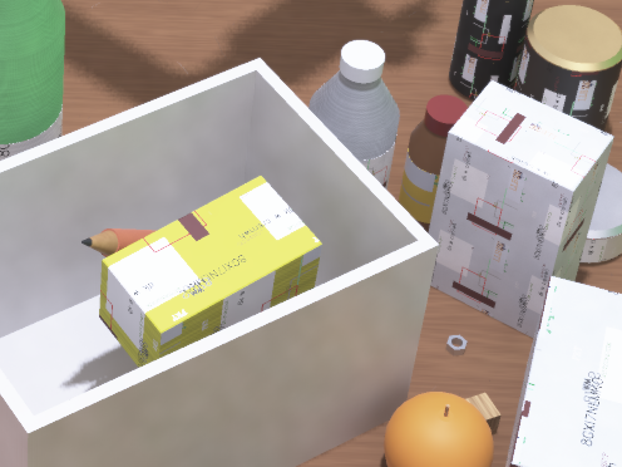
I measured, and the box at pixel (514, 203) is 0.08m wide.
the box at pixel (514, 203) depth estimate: 1.06m
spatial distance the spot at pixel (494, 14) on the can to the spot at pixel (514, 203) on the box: 0.17m
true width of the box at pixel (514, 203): 0.08m
